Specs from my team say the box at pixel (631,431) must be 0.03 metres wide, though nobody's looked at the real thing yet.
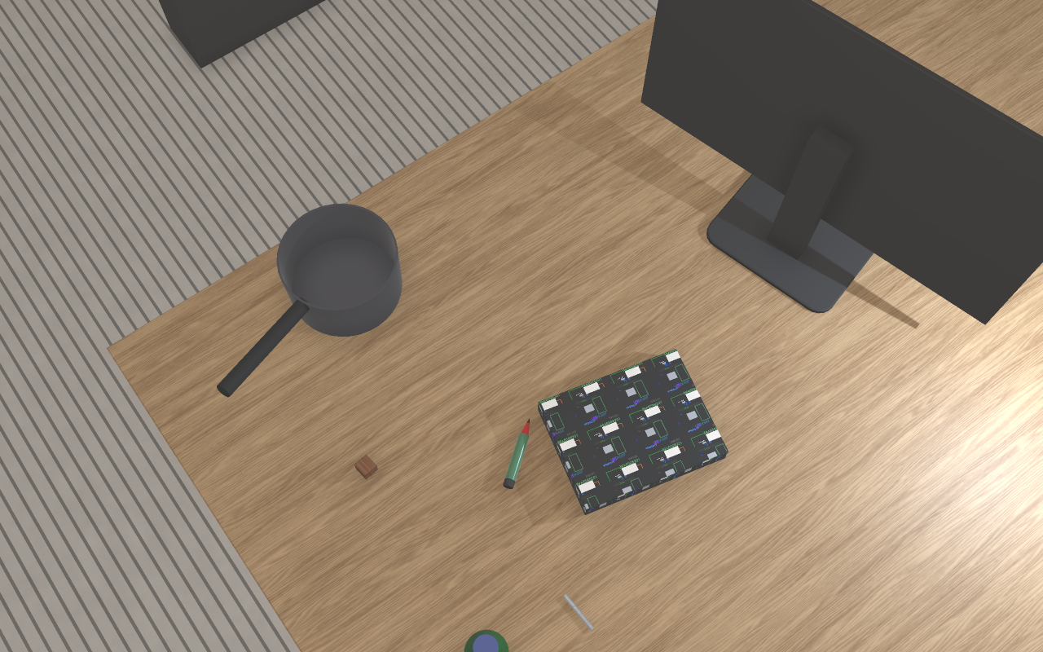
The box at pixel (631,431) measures 0.22 metres across.
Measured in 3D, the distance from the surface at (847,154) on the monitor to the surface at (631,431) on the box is 0.46 metres.
